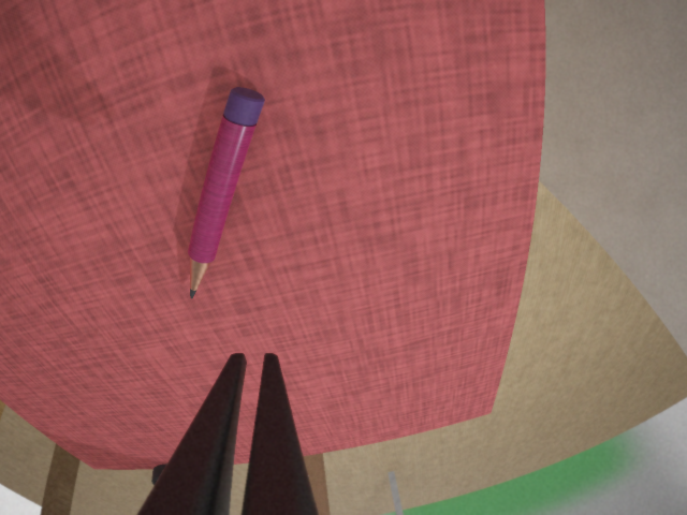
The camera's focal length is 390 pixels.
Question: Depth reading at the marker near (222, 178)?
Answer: 7 inches

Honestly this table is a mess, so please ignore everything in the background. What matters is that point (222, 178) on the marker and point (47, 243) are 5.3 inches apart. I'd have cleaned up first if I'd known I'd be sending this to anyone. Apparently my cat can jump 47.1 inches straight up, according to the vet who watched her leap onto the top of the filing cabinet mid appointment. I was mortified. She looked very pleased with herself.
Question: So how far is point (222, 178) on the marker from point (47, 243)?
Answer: 5.3 inches

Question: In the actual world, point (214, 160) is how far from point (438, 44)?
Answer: 4.7 inches

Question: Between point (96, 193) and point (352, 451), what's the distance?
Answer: 100.9 inches

